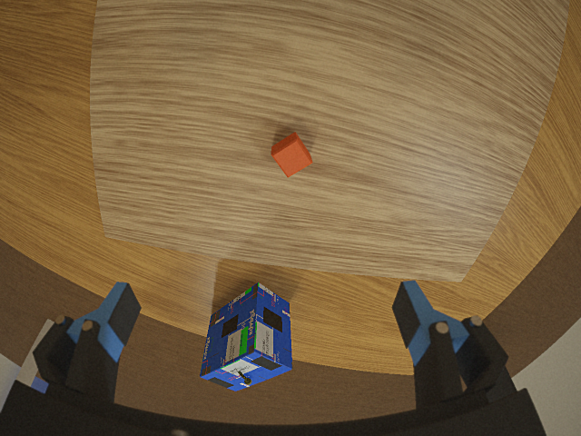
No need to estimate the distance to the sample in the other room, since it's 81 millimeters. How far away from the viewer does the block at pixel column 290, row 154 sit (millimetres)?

191 millimeters

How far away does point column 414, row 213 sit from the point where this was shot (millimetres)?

247 millimeters

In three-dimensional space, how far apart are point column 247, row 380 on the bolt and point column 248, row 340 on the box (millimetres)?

49 millimeters

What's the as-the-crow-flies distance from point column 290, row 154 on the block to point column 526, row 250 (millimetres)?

361 millimeters

